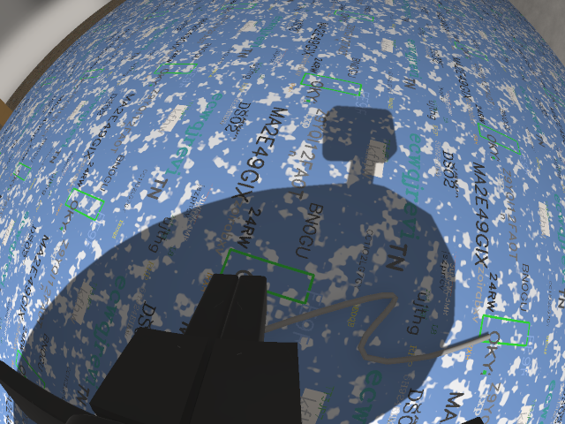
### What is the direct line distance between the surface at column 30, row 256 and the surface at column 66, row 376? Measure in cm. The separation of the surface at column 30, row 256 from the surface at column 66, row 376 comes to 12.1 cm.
12.1 cm.

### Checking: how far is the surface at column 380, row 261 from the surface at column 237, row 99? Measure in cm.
About 17.3 cm.

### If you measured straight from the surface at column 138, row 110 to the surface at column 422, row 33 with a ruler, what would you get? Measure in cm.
About 36.3 cm.

